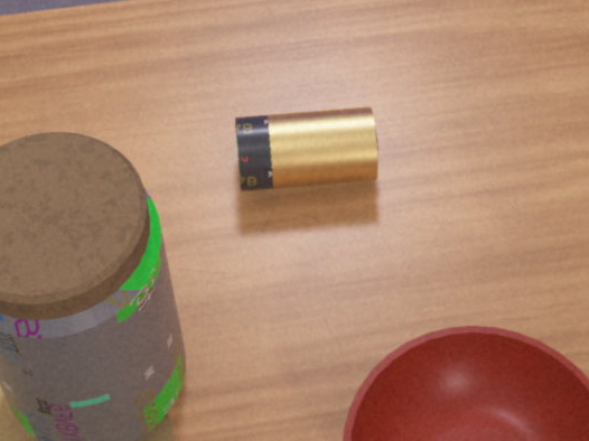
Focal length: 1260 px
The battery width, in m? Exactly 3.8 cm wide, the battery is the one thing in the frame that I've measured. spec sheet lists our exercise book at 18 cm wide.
0.038 meters wide.

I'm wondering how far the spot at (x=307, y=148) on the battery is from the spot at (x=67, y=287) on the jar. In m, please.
Straight line: 0.202 meters.

